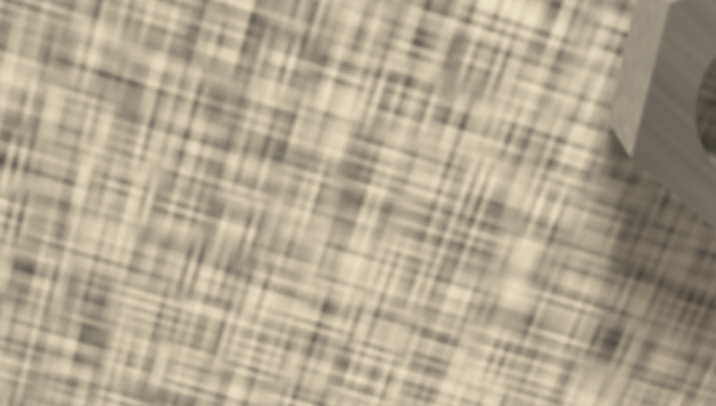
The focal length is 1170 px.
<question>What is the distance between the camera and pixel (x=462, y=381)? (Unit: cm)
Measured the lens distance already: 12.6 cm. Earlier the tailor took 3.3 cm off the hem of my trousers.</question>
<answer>12.6 cm</answer>
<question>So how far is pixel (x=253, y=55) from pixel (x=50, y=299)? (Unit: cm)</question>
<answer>3.4 cm</answer>
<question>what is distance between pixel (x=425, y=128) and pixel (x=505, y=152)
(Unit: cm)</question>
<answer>0.8 cm</answer>
